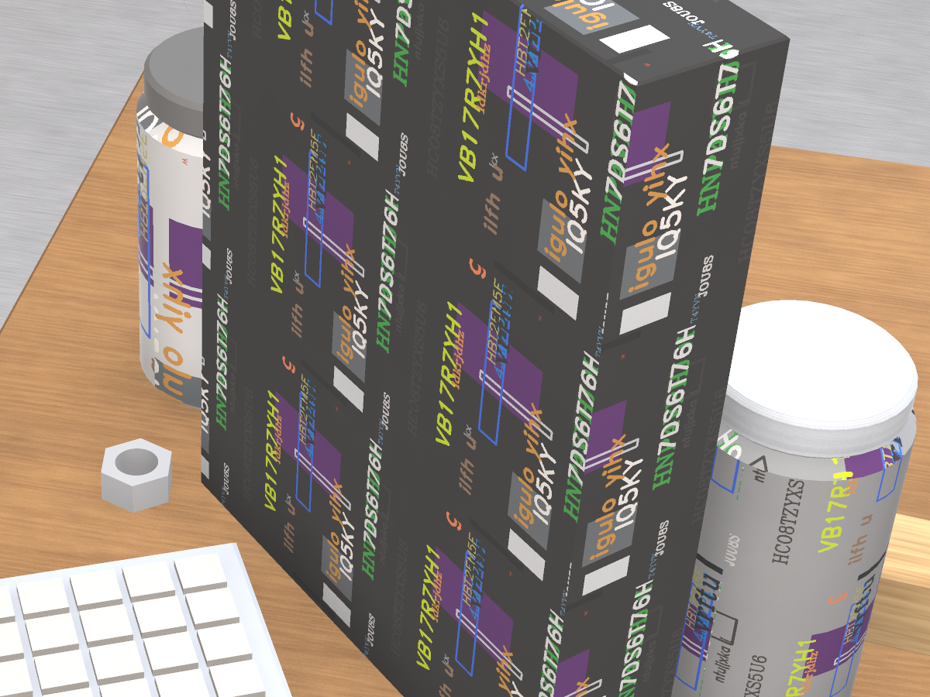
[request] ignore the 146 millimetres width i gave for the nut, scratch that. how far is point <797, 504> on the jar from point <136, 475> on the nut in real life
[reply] 288 millimetres
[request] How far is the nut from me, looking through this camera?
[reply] 866 millimetres
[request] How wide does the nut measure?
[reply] 27 millimetres
